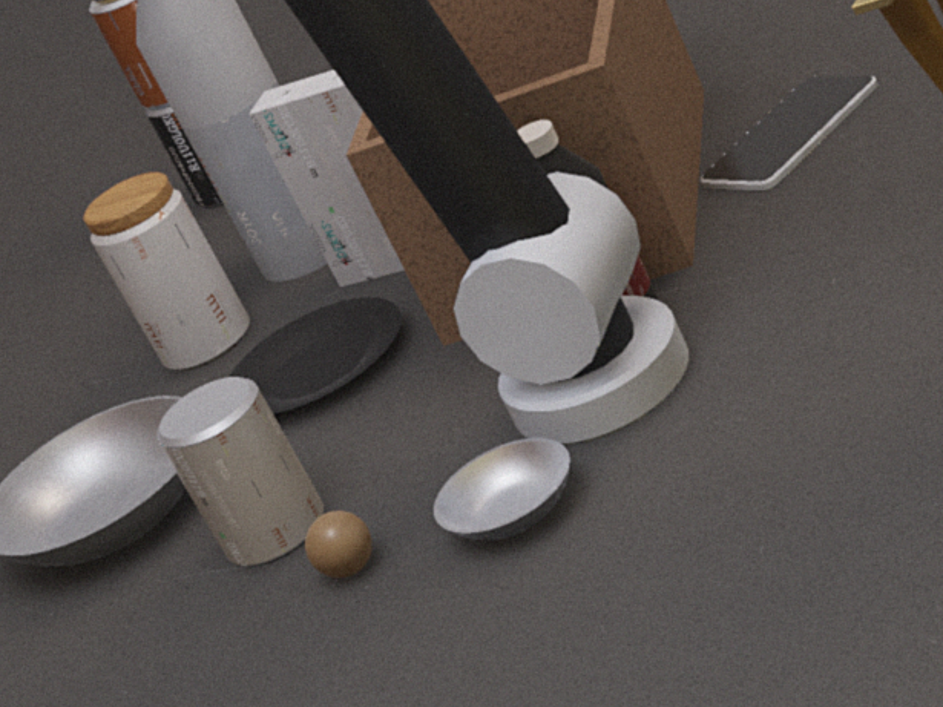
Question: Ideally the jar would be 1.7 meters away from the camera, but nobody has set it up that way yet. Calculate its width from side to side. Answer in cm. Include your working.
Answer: Distance ≈ 175.1 cm
Endpoints: (124, 296), (209, 247)
Apparent size = √((209 - 124)² + (296 - 247)²) = 98 px
Focal length ≈ 2180 px
Real size = distance · apparent size / focal length = 175.1 · 98 / 2180 = 7.9 cm
